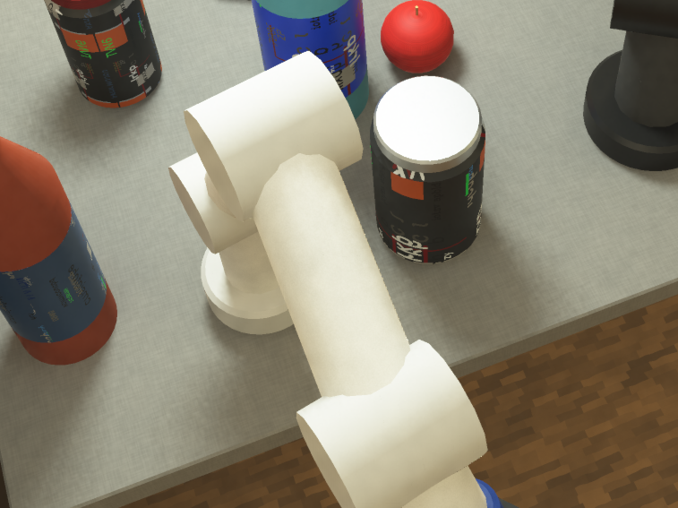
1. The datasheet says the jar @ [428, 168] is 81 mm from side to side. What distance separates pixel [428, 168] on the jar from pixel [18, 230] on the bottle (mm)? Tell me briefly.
I get 278 mm.
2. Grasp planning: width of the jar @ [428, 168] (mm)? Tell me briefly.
81 mm
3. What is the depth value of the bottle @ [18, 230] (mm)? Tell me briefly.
It's 789 mm away.
